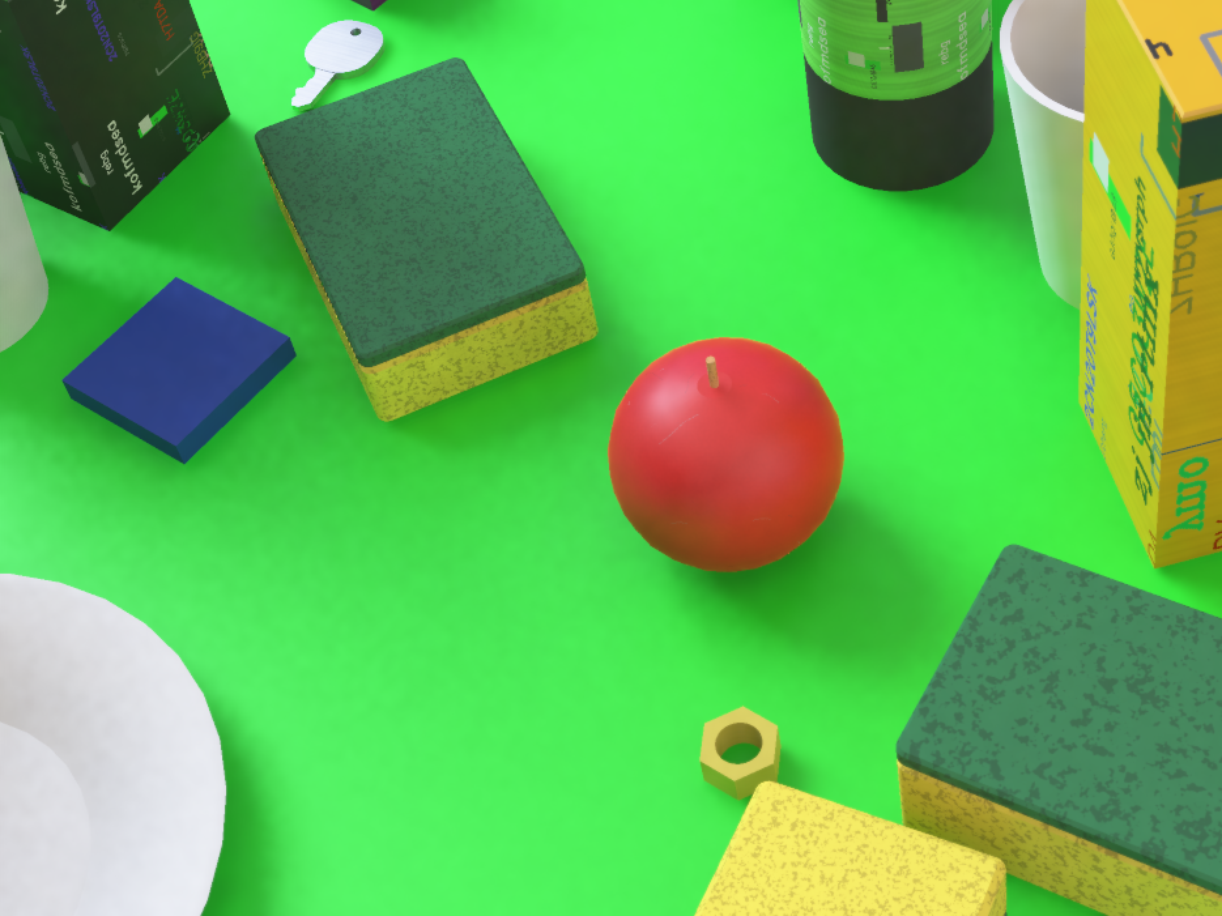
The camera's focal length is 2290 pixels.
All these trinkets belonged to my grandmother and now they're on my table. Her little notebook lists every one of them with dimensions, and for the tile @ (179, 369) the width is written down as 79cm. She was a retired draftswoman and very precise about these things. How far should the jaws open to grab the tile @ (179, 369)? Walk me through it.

79cm can't be right, so I'll go by the picture.
Distance from the camera ≈ 69.9 cm
Opposite edges: (118, 426), (238, 311)
Size in the image = √((238 - 118)² + (426 - 311)²) = 166 px
Physical size = distance from the camera × size in the image / focal length = 69.9 × 166 / 2290 = 5.1 cm
